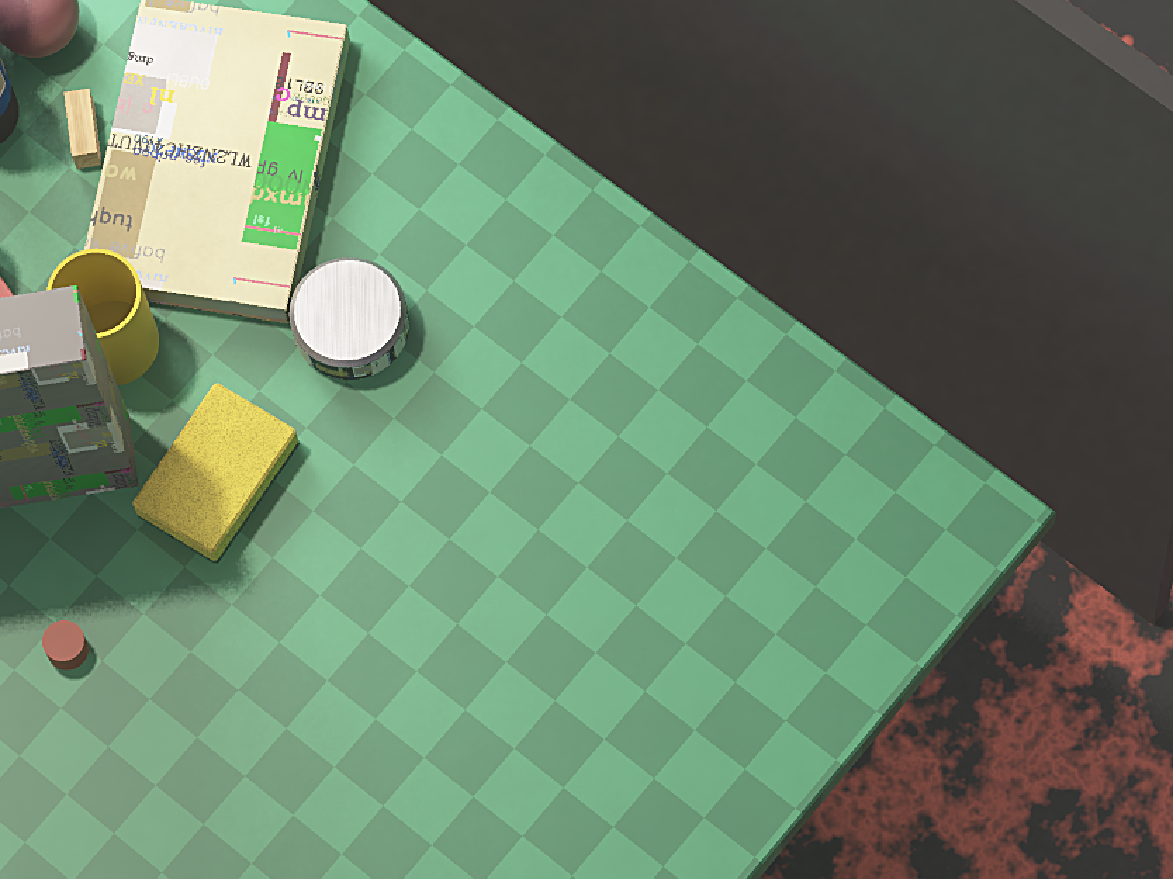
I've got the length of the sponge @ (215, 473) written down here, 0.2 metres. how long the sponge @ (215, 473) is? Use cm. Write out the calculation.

True size ≈ 20.0 cm (as stated)
No estimate is needed, so the answer is 20.0 cm.
